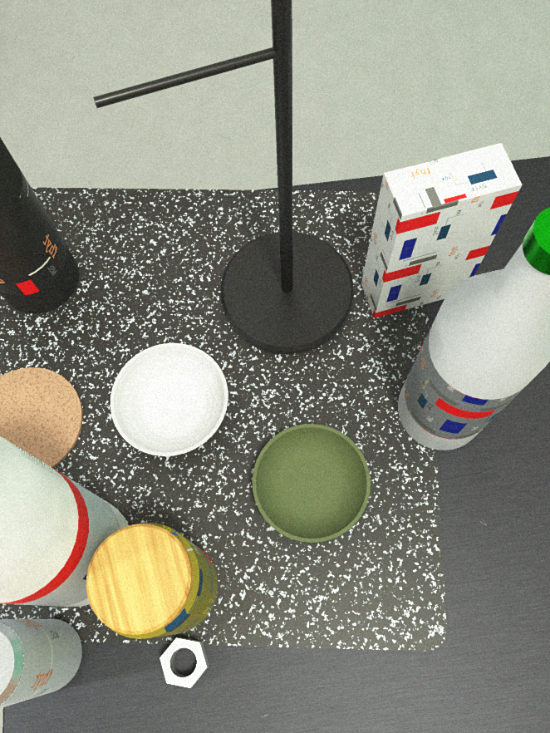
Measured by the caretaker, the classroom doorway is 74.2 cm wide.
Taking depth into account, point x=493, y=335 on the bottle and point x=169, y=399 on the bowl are 31.4 cm apart.
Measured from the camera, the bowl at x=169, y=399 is 61.6 cm away.
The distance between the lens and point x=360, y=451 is 57.4 cm.
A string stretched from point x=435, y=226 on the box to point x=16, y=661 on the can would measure 40.5 cm.
